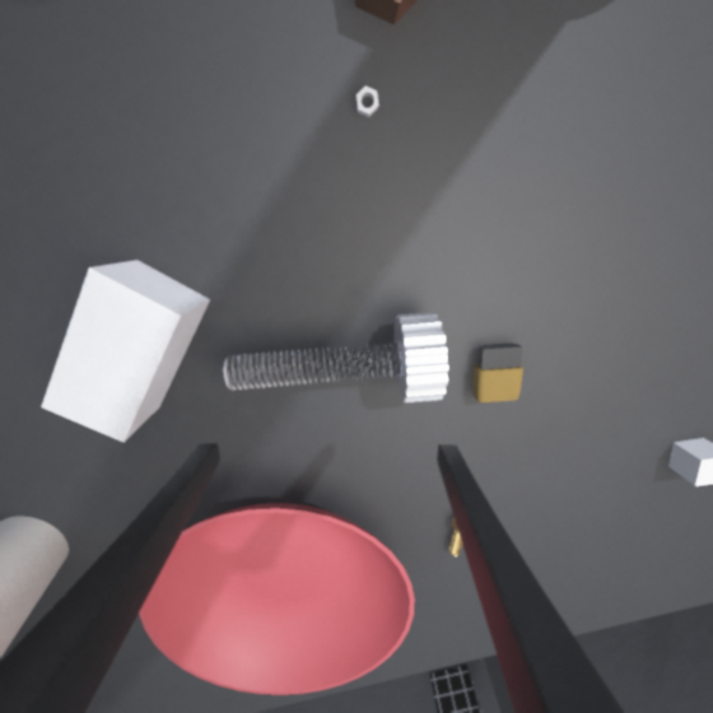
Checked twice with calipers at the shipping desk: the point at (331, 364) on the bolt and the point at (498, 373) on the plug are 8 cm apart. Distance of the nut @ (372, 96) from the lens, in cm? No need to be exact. 13 cm.
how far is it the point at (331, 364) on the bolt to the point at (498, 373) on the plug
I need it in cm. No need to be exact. 8 cm.
